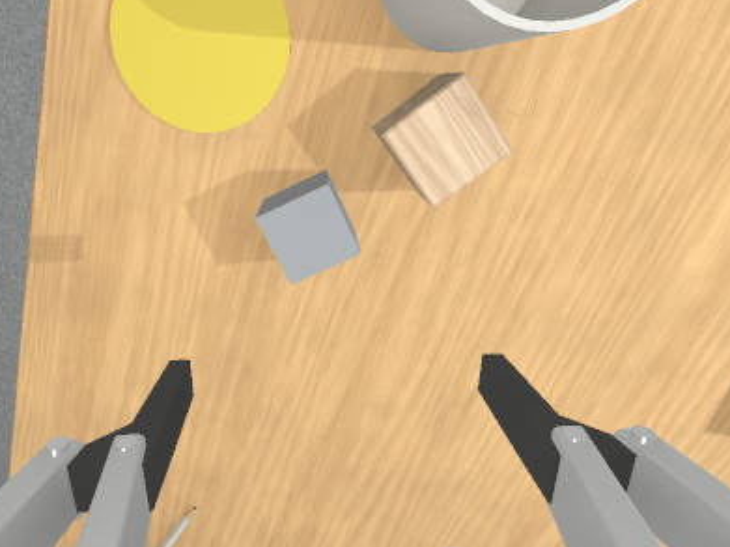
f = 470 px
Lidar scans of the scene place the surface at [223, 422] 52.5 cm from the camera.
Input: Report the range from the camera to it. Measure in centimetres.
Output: 52.5 cm
